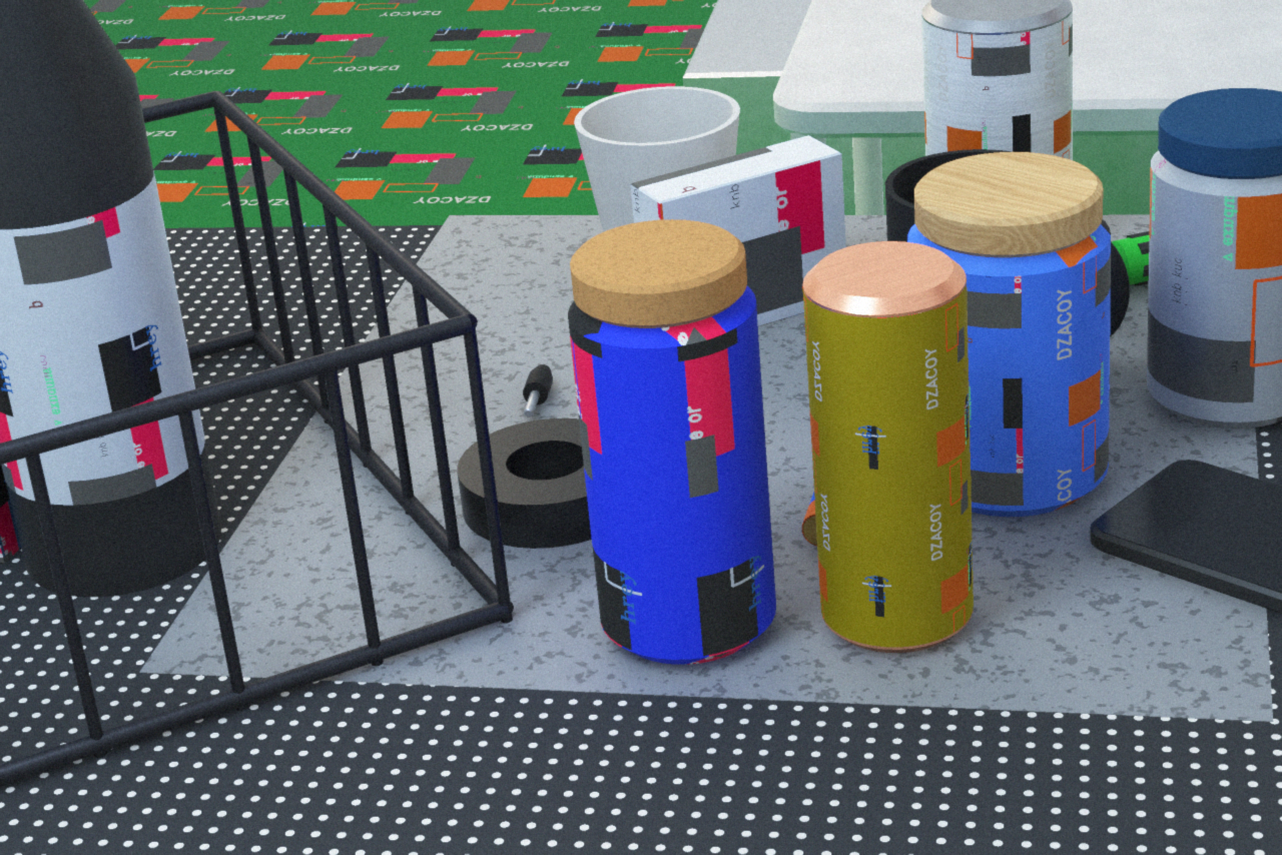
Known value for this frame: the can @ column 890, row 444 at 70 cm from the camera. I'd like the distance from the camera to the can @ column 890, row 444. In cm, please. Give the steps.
Distance from the camera = 70.0 cm, as given
There's nothing to calculate: the depth is 70.0 cm.
